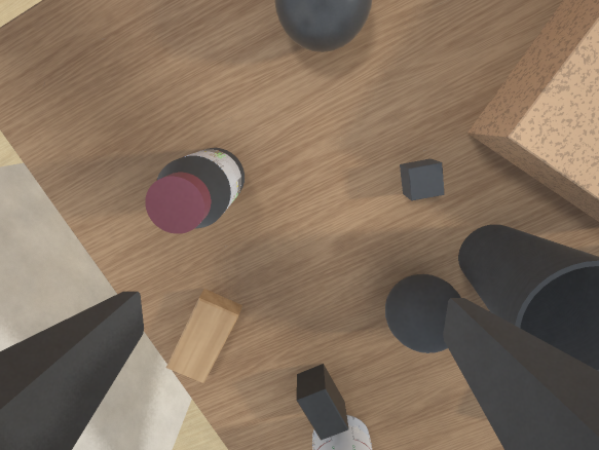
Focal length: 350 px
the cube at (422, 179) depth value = 23.9 centimeters.
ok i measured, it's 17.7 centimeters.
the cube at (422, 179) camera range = 17.7 centimeters.
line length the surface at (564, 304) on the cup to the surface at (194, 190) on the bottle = 18.1 centimeters.
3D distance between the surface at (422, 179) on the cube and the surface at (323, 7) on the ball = 9.1 centimeters.
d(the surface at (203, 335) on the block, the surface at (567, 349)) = 18.4 centimeters.
